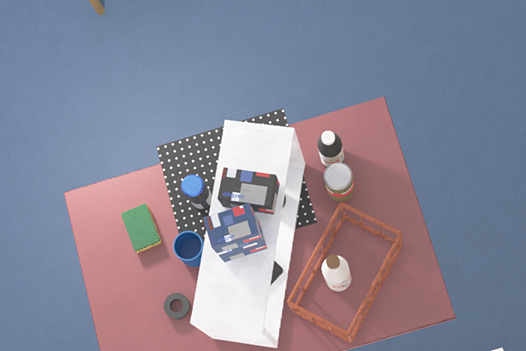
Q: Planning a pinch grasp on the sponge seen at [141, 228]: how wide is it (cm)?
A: 7 cm
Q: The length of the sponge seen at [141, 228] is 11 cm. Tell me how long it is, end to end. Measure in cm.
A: 11 cm
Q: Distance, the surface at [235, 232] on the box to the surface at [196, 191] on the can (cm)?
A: 42 cm
